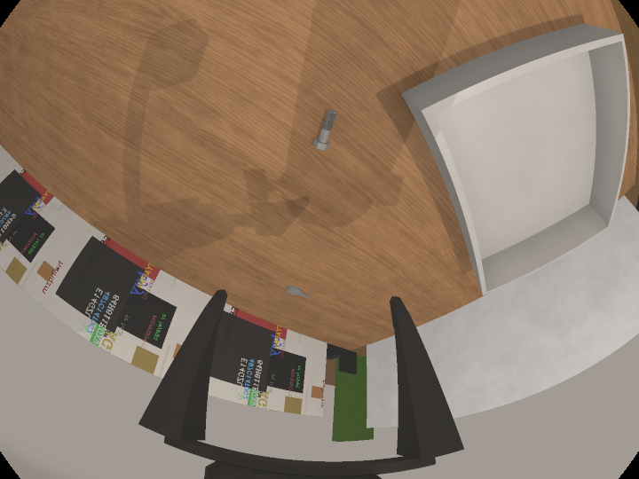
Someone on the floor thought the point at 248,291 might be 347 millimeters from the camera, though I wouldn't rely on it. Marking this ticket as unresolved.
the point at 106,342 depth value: 318 millimeters.
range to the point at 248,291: 411 millimeters.
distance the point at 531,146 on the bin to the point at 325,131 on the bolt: 228 millimeters.
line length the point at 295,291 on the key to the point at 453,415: 438 millimeters.
